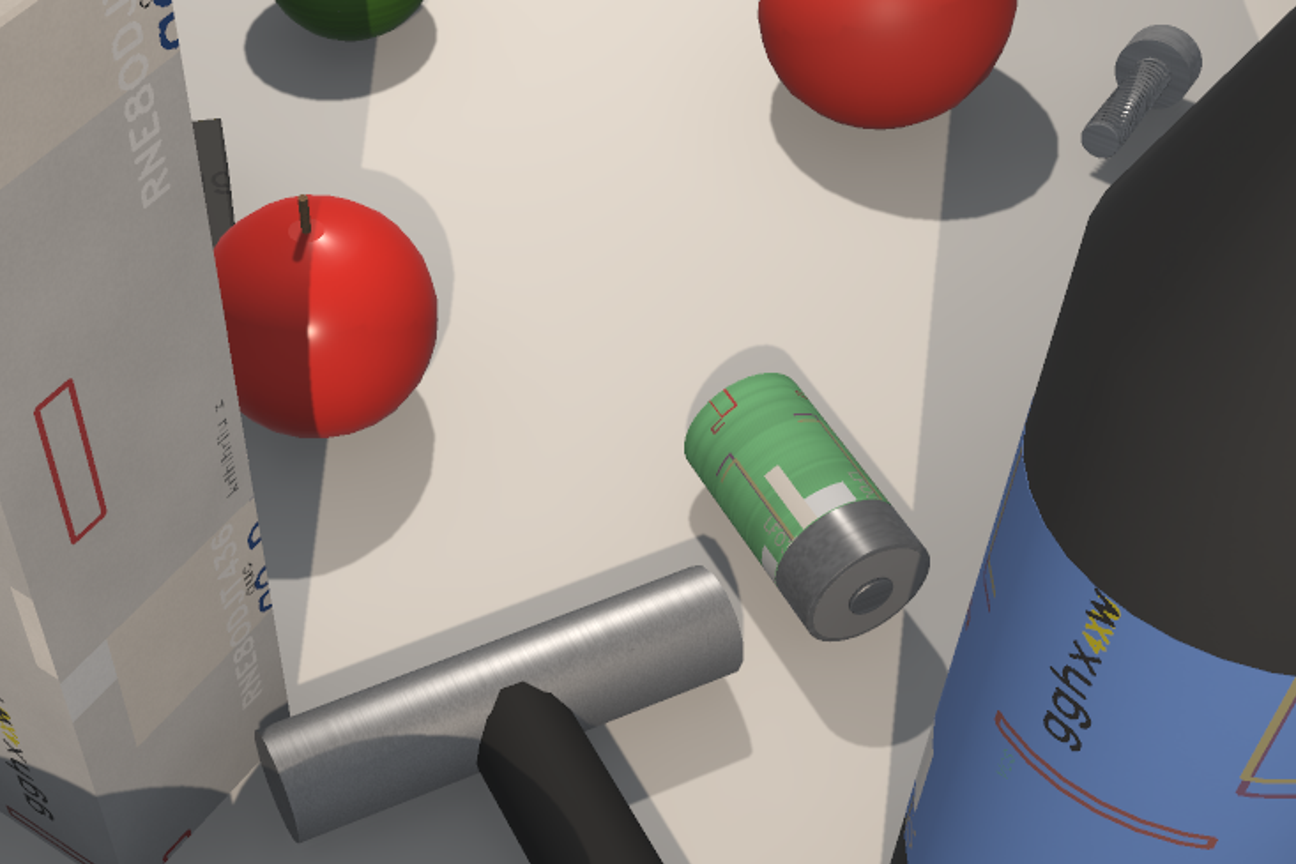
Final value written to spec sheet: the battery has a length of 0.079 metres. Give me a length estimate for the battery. 0.079 metres
